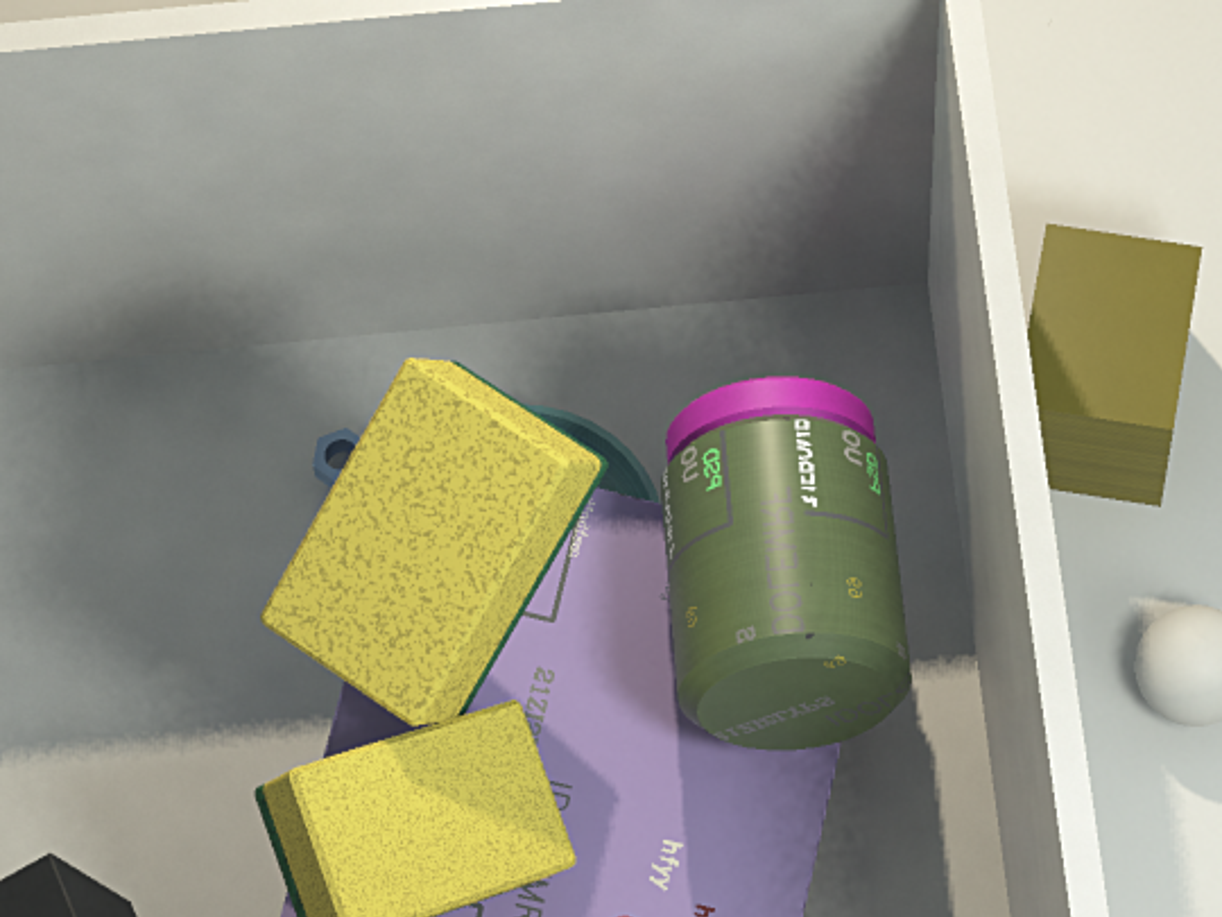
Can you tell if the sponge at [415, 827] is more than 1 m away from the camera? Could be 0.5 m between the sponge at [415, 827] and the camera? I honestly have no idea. Yes.
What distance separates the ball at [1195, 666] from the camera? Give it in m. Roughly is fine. Seen from the camera, the ball at [1195, 666] lies at a depth of 1.5 m.
